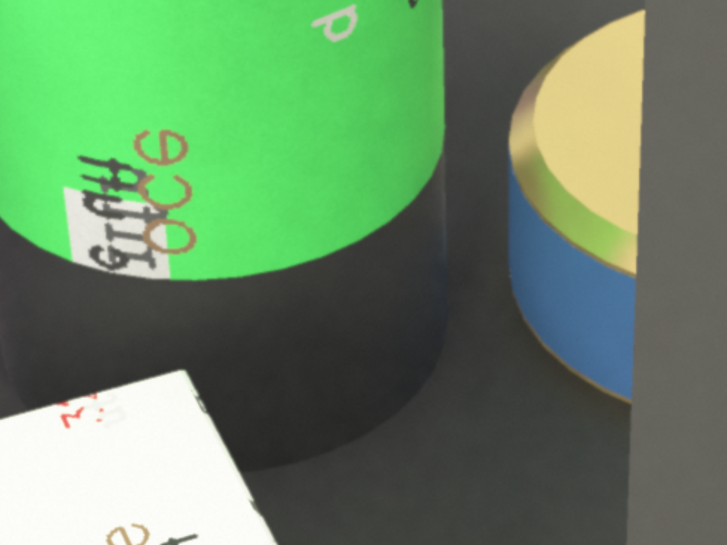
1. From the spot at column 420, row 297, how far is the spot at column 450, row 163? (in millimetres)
approximately 66 millimeters
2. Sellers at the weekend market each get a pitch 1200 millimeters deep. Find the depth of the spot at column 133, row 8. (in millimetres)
approximately 383 millimeters
